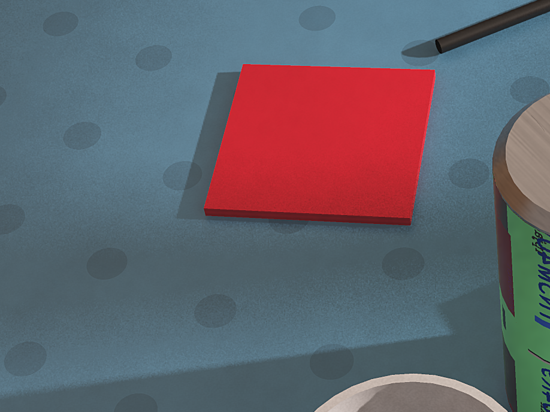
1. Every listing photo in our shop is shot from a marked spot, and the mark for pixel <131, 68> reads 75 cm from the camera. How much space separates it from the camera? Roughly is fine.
75 cm.
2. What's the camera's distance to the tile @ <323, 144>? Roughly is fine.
70 cm.
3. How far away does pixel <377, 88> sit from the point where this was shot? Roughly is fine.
72 cm.
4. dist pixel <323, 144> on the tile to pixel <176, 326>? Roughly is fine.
10 cm.
